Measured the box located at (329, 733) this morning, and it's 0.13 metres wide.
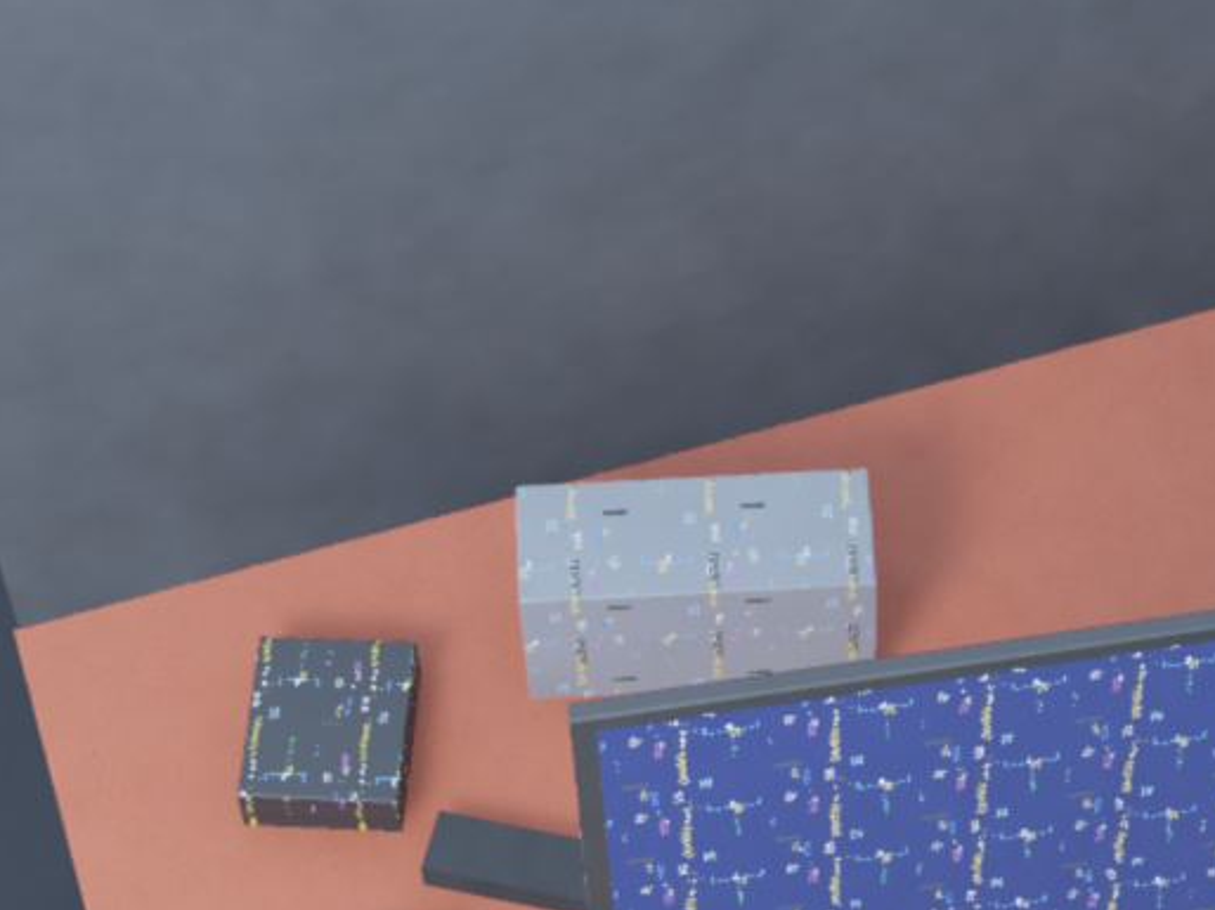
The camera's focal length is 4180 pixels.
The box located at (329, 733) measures 0.13 metres across.
